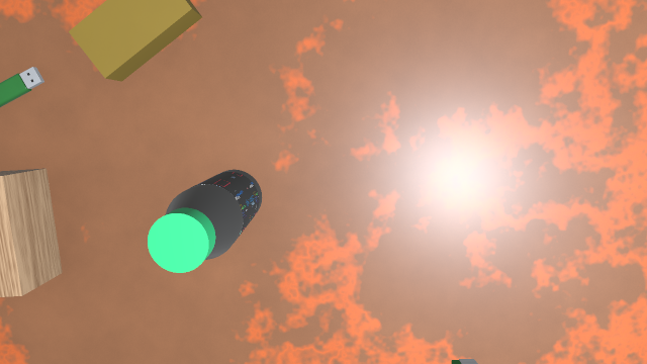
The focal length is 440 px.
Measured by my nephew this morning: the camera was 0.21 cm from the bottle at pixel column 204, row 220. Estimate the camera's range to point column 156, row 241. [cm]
21.5 cm

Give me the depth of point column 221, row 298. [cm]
35.6 cm

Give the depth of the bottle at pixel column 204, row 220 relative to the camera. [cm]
That 0.21 cm doesn't fit this picture. I'd estimate 22 cm.

